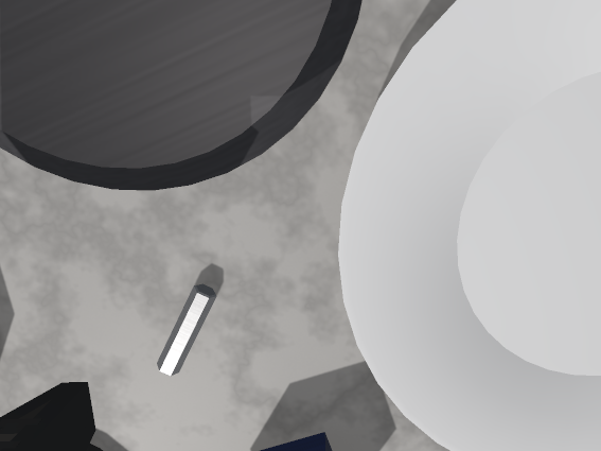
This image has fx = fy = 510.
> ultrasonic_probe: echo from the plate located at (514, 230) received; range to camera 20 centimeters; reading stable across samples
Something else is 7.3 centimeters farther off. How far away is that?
That would be 27.3 centimeters.
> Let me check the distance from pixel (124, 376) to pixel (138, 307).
I get 3.5 centimeters.
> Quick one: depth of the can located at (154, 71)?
That's 6.9 centimeters.
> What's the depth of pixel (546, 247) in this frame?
The depth is 20.2 centimeters.
